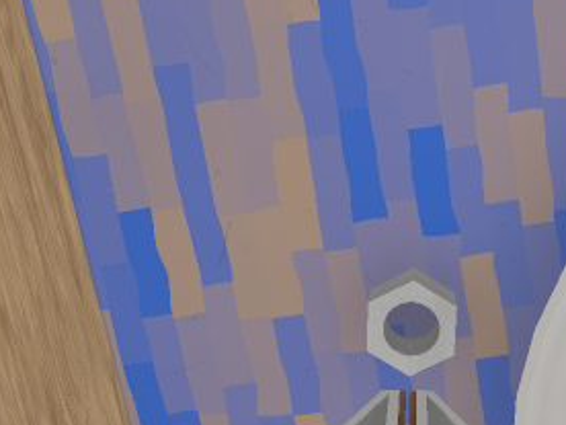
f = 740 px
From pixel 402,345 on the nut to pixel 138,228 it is 0.09 metres.
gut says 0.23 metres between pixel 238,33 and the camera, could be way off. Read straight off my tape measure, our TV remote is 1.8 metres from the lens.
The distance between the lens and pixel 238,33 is 0.22 metres.
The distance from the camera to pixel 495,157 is 0.21 metres.
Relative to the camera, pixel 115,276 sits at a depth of 0.24 metres.
